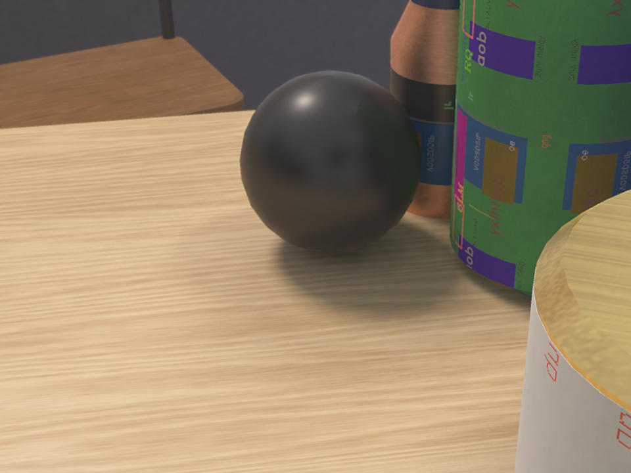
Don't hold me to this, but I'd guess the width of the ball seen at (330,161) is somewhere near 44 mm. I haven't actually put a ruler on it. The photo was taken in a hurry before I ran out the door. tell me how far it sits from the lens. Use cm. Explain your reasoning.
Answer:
True size ~ 6.4 cm
Endpoints: (242, 146), (419, 177)
Apparent size = sqrt((419 - 242)**2 + (177 - 146)**2) = 180 px
Focal length ~ 950 px
Distance from the camera = focal length * true size / apparent size = 950 * 6.4 / 180 = 33.8 cm
